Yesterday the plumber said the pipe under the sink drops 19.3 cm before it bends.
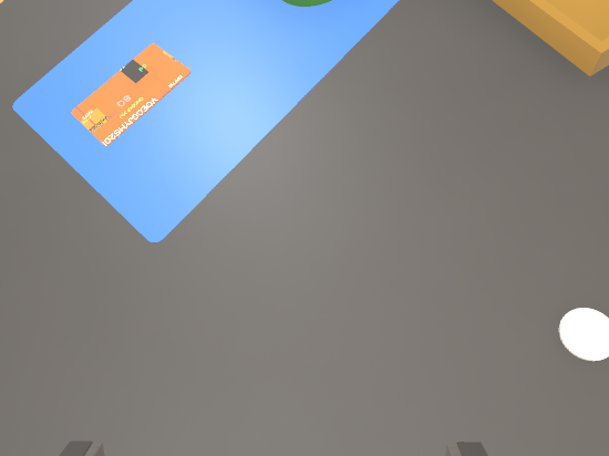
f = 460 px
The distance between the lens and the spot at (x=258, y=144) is 30.9 cm.
